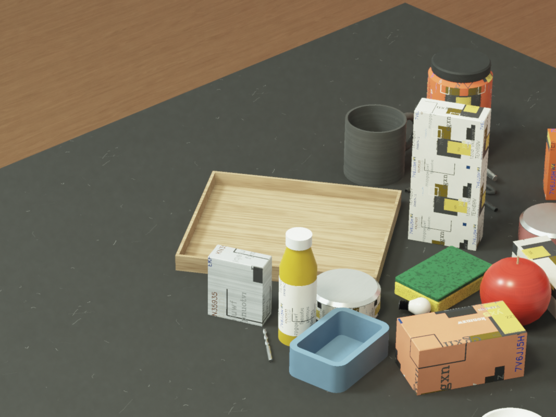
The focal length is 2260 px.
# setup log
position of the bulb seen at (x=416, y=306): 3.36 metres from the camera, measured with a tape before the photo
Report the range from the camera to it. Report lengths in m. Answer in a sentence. No need to estimate: it's 3.36 metres.
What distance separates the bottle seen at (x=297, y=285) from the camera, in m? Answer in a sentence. The depth is 3.25 metres.
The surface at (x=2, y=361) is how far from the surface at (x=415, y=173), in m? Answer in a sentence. It comes to 0.71 metres.
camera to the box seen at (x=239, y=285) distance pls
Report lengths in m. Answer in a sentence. The depth is 3.32 metres.
